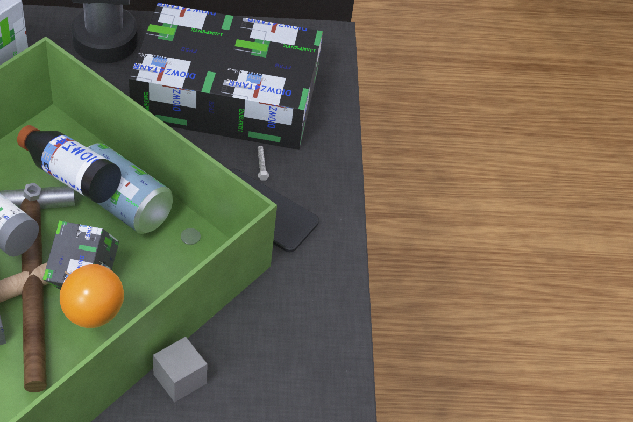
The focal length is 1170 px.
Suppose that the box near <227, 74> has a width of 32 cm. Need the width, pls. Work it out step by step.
Physical size = 32.0 cm (your figure)
Answer: 32.0 cm
